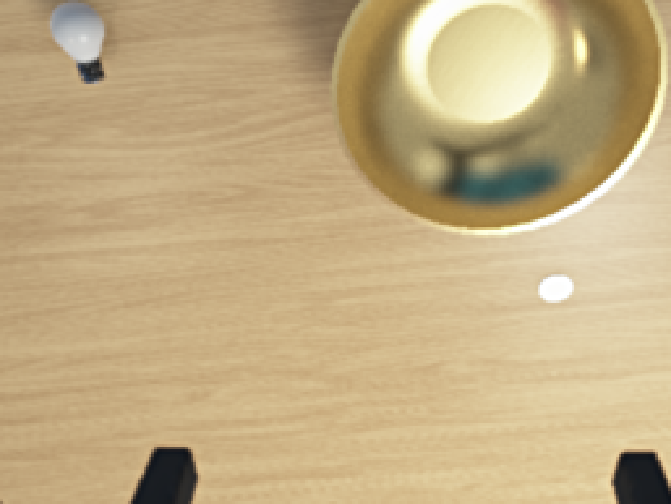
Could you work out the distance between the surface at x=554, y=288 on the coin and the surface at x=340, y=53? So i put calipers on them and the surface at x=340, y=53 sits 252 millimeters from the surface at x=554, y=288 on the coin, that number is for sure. 252 millimeters
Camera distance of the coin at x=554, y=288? 502 millimeters
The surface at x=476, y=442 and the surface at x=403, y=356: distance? 133 millimeters
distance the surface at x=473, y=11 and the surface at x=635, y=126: 110 millimeters
